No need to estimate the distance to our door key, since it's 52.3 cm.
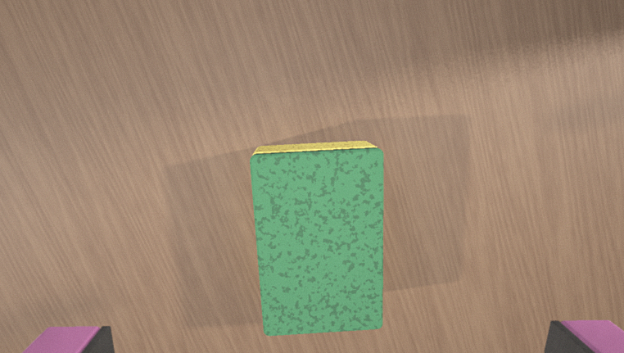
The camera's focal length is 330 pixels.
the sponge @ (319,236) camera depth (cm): 15.3
